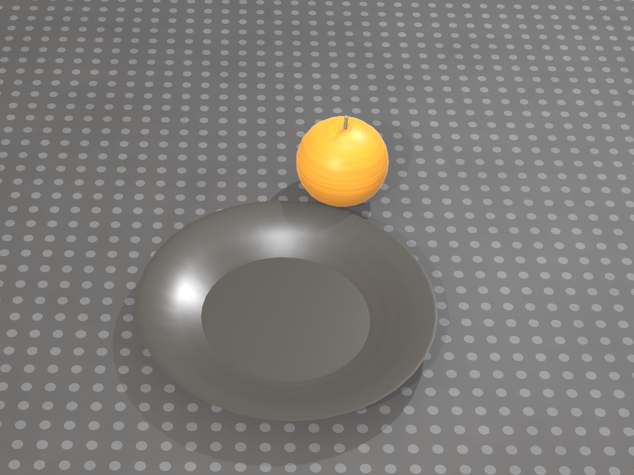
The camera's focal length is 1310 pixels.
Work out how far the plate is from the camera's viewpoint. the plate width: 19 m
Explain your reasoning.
19 m can't be right, so I'll go by the picture.
Actual size ~ 18.6 cm
Edge pixels: (135, 302), (436, 318)
Size in pixels = sqrt((436 - 135)**2 + (318 - 302)**2) = 301 px
Depth = focal length * actual size / size in pixels = 1310 * 18.6 / 301 = 81.0 cm
